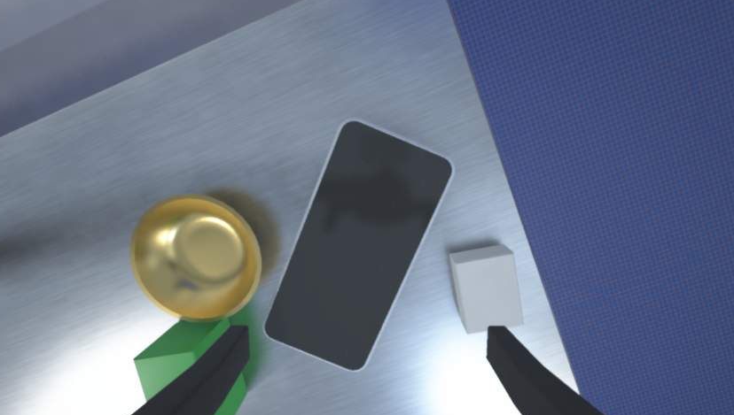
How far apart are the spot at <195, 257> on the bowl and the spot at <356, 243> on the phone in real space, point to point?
10.8 centimeters
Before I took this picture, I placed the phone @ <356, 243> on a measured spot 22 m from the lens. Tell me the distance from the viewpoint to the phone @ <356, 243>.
Roughly 22.1 centimeters. The 22 m figure must have the wrong number or unit.
